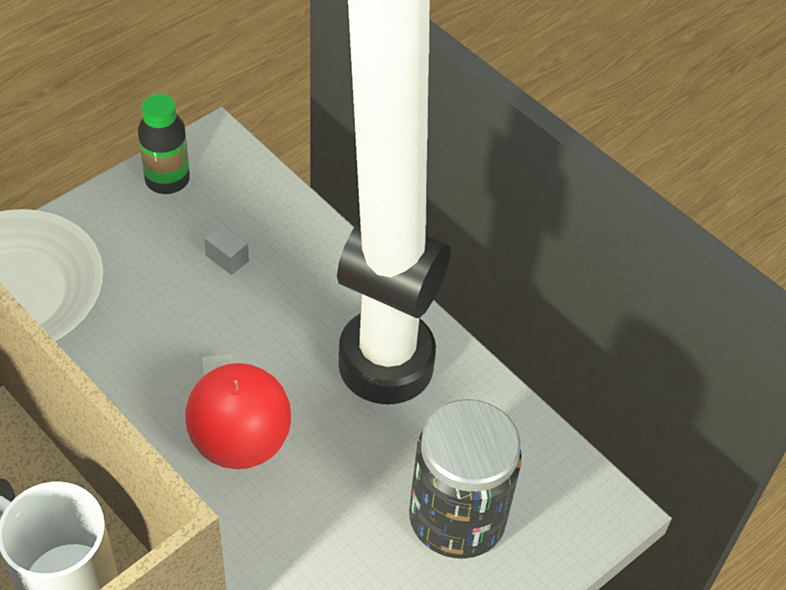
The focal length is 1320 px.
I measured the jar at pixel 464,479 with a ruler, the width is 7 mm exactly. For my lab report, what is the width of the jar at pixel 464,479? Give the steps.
7 mm can't be right, so I'll go by the picture.
Depth ≈ 94.6 cm
Edge pixels: (413, 470), (514, 487)
Span in pixels = √((514 - 413)² + (487 - 470)²) = 102 px
Real span = depth · span in pixels / focal length = 94.6 · 102 / 1320 = 7.3 cm
